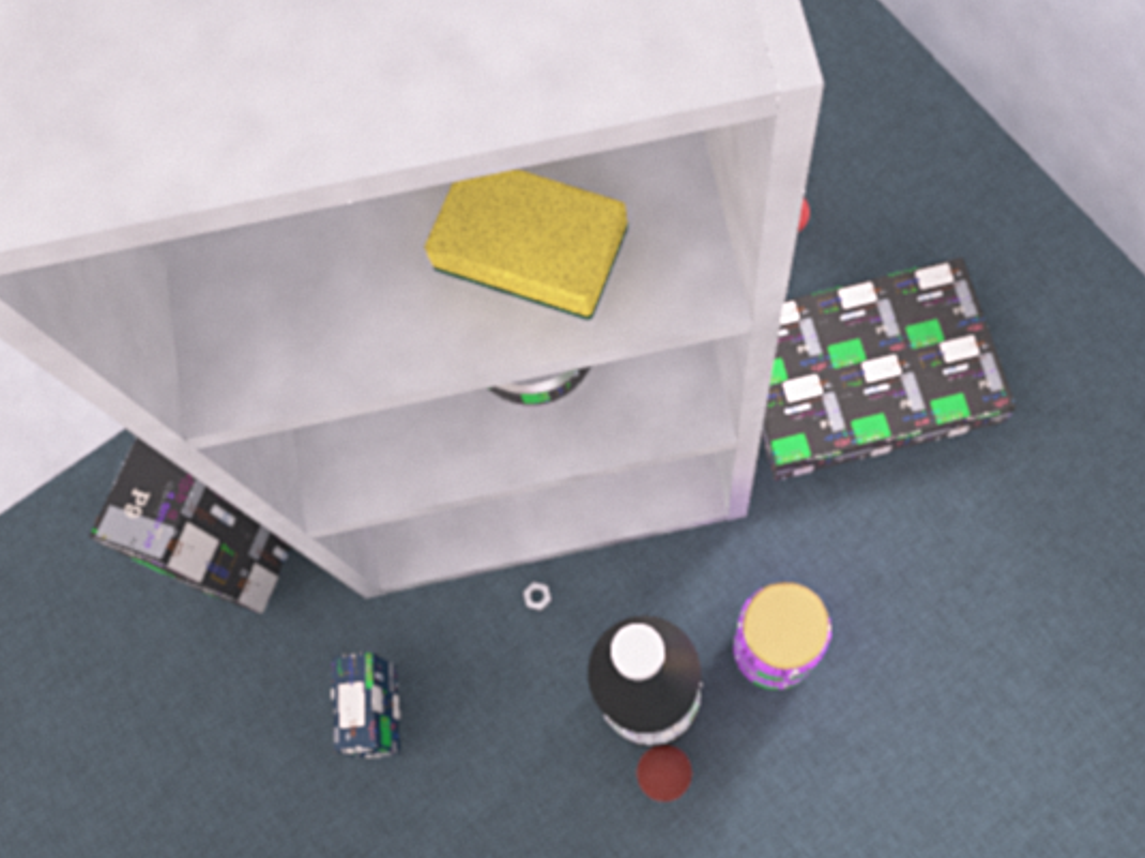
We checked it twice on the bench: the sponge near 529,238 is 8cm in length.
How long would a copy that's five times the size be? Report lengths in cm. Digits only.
40
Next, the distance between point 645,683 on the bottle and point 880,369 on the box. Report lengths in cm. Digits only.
35
